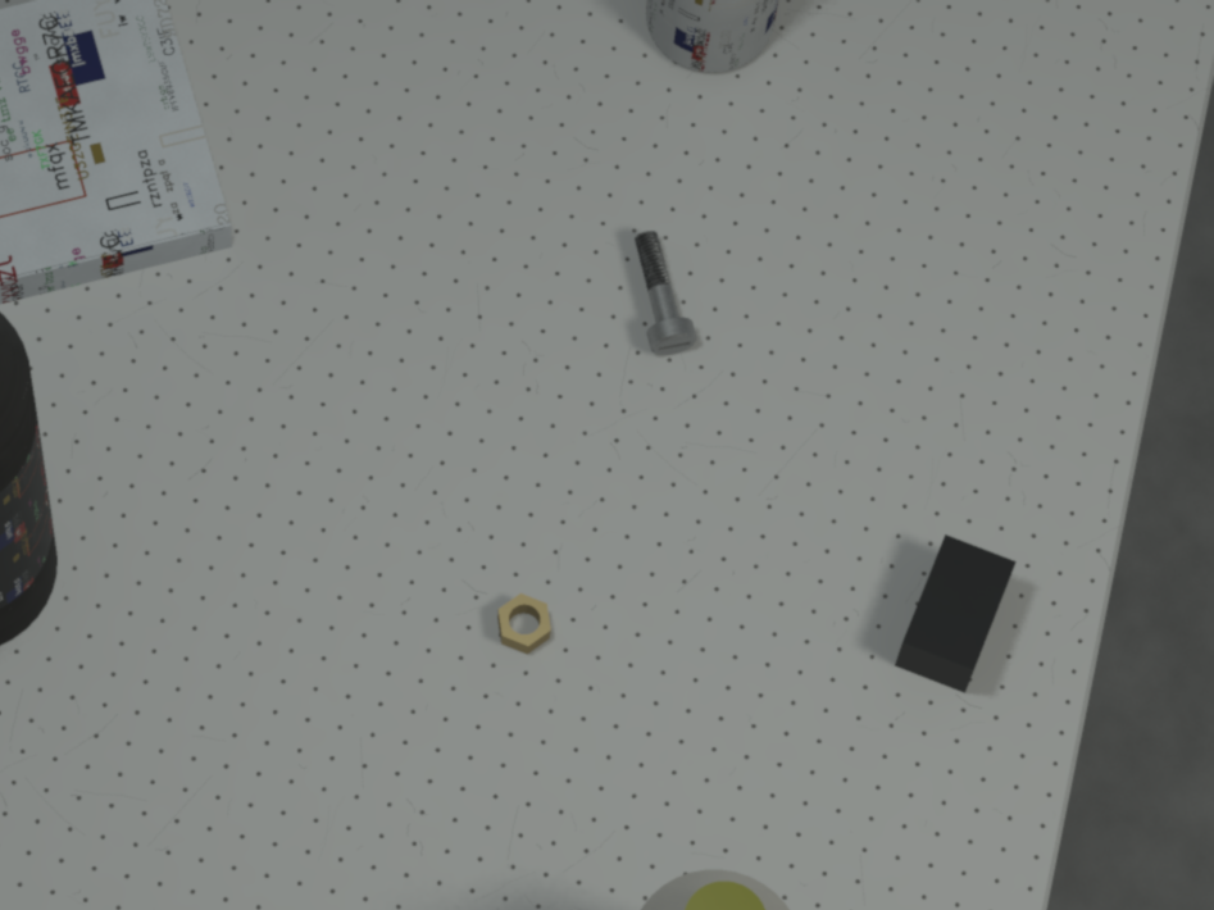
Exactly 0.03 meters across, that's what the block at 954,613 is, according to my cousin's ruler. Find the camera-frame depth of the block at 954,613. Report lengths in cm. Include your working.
Actual size: about 3.0 cm (as stated)
Edges: (919, 599), (990, 627)
Apparent size = sqrt((990 - 919)^2 + (627 - 599)^2) = 76 px
Focal length: about 4830 px
Depth = focal length * actual size / apparent size = 4830 * 3.0 / 76 = 190.7 cm
